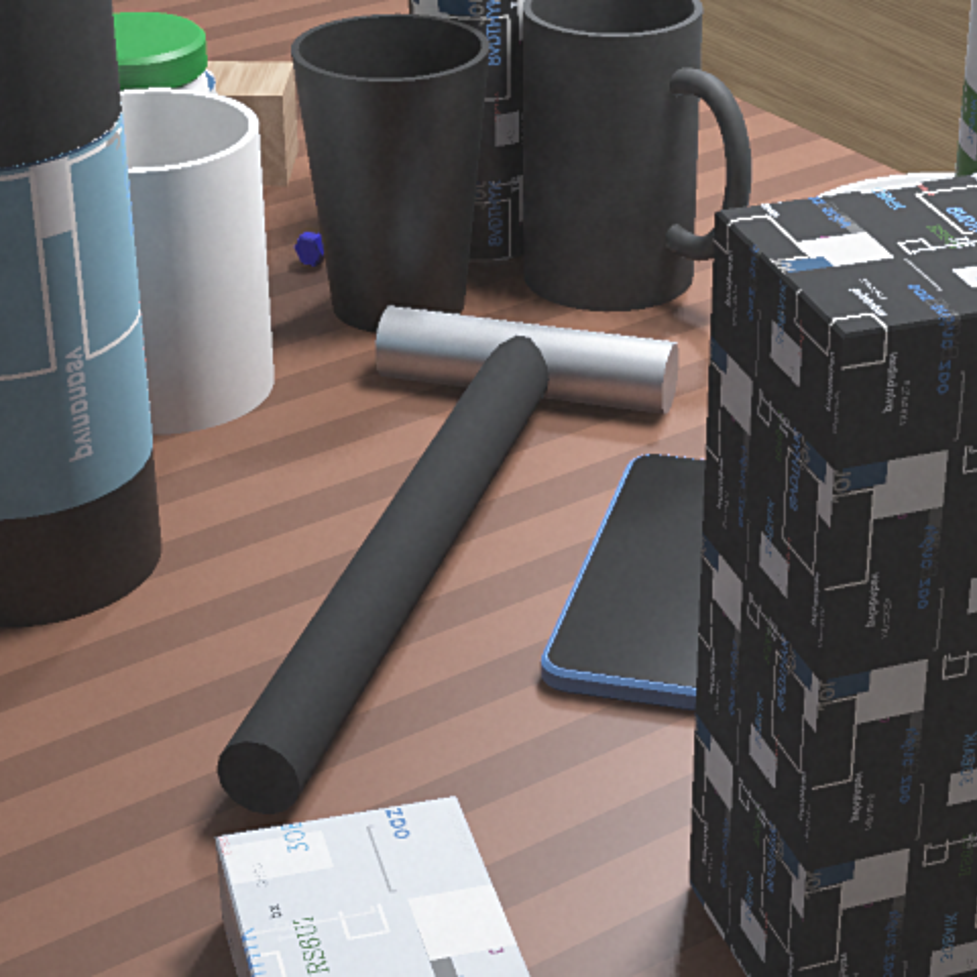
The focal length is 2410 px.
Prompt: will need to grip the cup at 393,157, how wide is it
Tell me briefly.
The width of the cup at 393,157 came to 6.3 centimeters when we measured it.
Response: 6.3 centimeters, as you mentioned.

